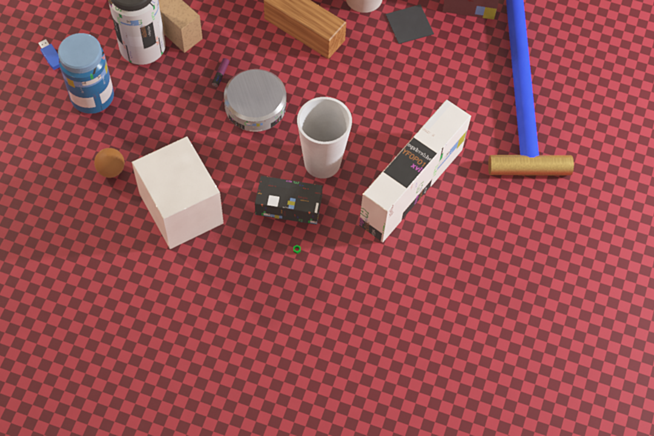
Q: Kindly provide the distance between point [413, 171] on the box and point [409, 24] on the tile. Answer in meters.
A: 0.3 meters
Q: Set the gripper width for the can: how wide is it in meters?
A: 0.08 meters
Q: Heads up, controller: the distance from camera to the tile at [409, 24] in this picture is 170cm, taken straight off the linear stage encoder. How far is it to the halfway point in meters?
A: 0.85 meters
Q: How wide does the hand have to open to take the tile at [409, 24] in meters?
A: 0.05 meters
